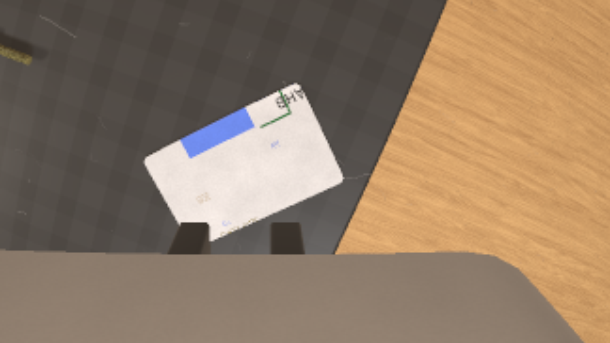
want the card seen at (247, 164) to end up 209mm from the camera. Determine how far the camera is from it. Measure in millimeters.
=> 245
